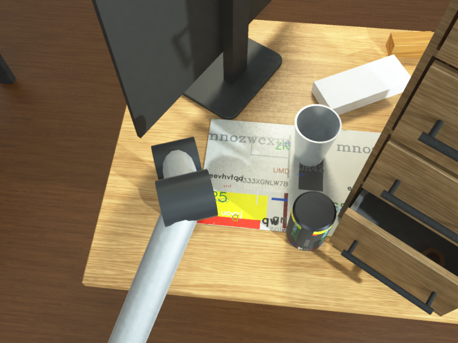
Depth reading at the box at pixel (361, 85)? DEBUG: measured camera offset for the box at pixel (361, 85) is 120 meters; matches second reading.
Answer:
120 meters can't be right. It looks like about 0.994 meters.
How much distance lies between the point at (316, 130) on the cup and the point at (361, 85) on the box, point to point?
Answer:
0.164 meters.
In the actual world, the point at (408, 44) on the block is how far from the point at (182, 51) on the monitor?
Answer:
0.539 meters.
